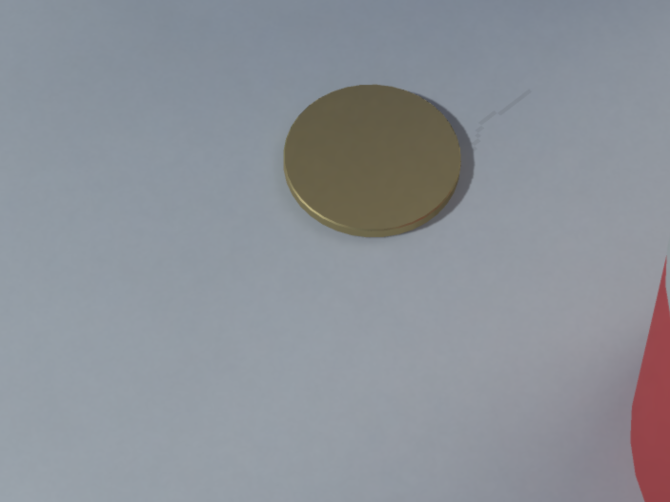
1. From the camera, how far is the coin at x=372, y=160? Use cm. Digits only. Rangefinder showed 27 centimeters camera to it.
27
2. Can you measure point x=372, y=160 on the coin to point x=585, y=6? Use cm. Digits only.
3.3
